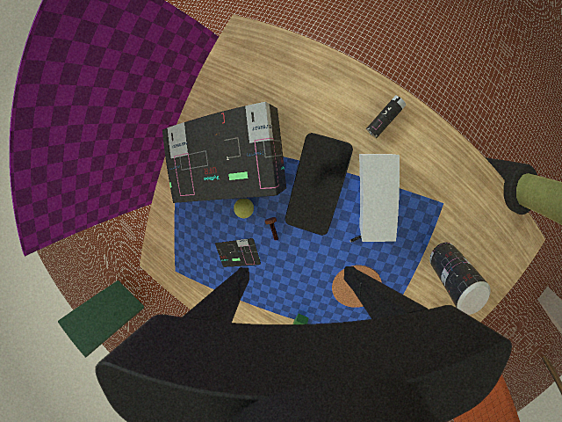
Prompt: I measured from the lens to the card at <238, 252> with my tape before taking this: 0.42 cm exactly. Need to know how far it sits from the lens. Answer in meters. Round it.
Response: Roughly 0.42 m. The 0.42 cm figure must have the wrong number or unit.

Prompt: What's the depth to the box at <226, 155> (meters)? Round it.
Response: 0.31 m

